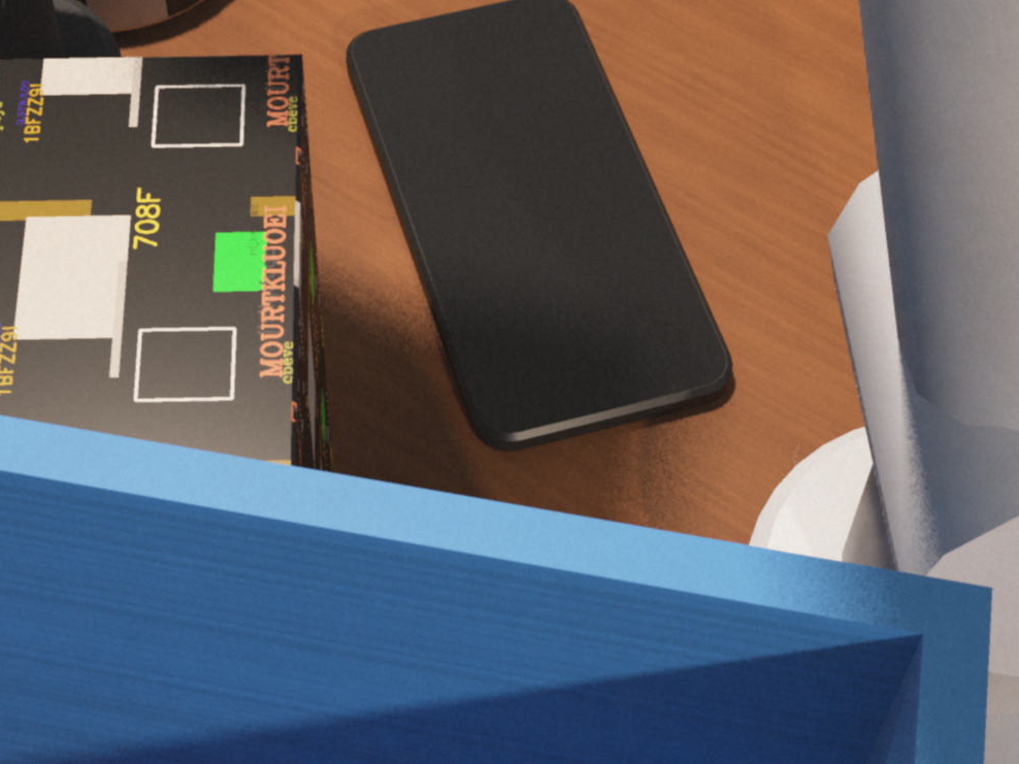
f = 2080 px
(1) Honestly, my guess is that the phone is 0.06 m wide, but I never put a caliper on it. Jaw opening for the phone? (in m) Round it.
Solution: 0.07 m
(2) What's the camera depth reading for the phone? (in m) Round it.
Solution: 0.56 m
